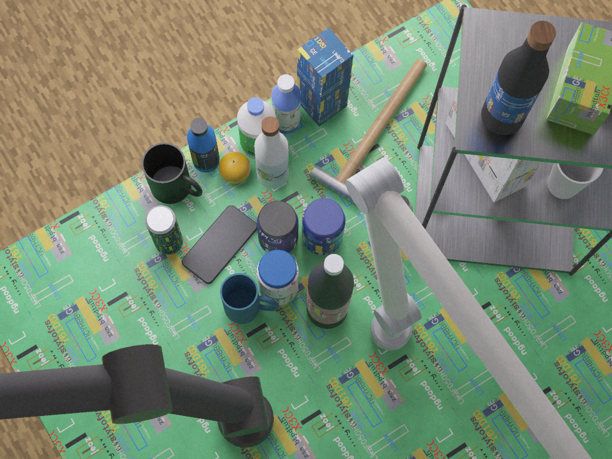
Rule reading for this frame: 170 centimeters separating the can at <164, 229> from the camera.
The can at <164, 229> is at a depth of 170 centimeters.
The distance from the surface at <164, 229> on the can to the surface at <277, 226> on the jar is 20 centimeters.
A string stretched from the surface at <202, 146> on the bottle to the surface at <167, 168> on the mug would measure 14 centimeters.
